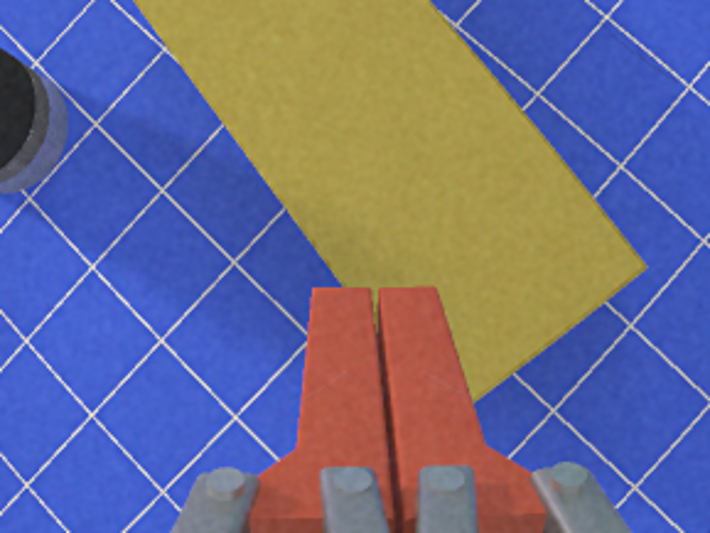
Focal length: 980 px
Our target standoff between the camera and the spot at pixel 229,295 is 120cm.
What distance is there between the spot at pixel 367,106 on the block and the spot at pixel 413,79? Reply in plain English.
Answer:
A straight line from the spot at pixel 367,106 on the block to the spot at pixel 413,79 would be 1.4cm long.
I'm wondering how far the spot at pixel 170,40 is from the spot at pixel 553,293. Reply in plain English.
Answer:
Between the spot at pixel 553,293 and the spot at pixel 170,40, the distance is 12.3cm.
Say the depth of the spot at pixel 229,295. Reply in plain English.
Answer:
In camera coordinates, the spot at pixel 229,295 has a depth of 31cm.
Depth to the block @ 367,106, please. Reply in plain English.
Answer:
Measured from the camera, the block @ 367,106 is 24.9cm away.
